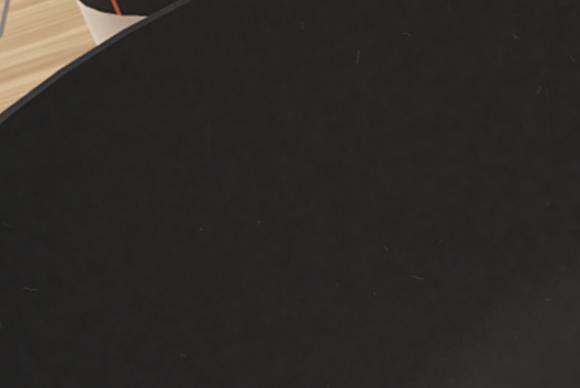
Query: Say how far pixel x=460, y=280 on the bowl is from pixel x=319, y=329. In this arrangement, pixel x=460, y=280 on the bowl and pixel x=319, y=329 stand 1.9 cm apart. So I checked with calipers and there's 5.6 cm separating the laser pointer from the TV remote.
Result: It's 1.9 cm.
